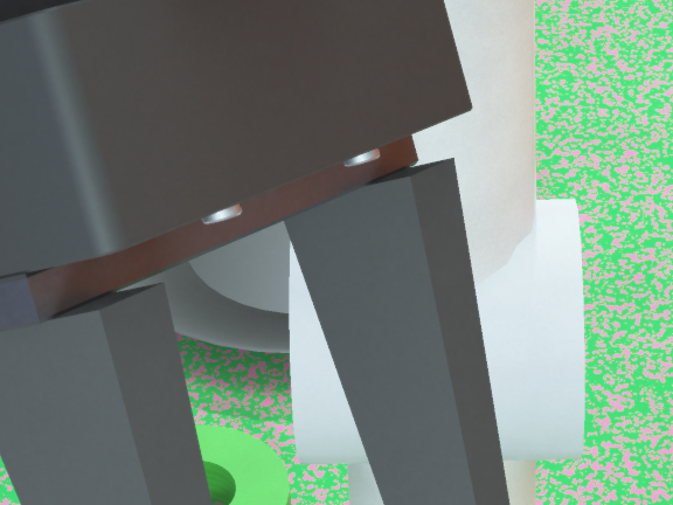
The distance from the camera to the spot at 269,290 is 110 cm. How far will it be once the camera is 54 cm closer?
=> 56 cm
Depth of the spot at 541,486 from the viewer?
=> approx. 99.8 cm
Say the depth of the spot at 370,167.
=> approx. 38.1 cm
